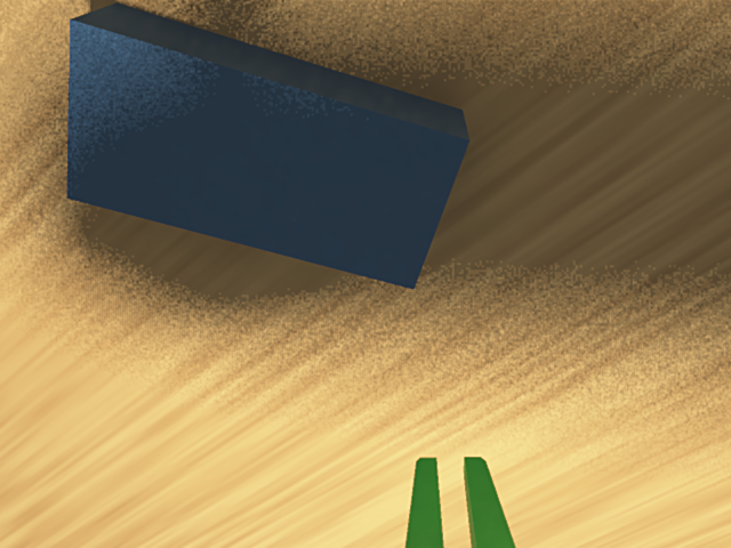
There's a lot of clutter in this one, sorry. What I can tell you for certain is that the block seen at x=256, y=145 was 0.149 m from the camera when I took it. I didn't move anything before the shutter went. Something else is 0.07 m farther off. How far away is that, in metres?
0.219 m

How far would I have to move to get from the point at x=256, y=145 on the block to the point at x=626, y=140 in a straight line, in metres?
0.1 m

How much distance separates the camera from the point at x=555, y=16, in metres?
0.152 m

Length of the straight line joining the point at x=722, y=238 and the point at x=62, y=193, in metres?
0.198 m

